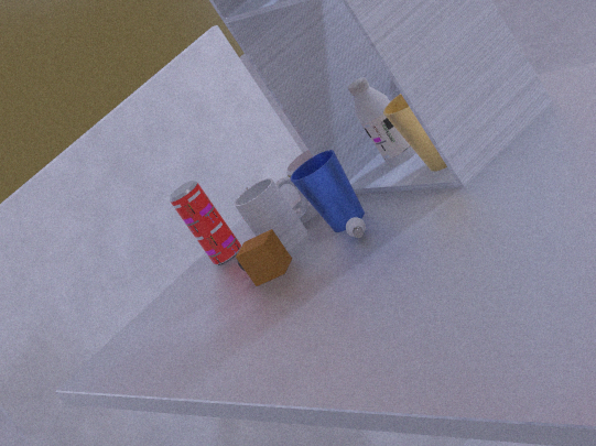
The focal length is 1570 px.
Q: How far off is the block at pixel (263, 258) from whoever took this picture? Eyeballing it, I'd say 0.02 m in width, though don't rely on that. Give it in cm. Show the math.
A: Real size ~ 6.6 cm
Edges: (245, 270), (282, 245)
Size in the image = sqrt((282 - 245)**2 + (270 - 245)**2) = 45 px
Distance = focal length * real size / size in the image = 1570 * 6.6 / 45 = 230.3 cm
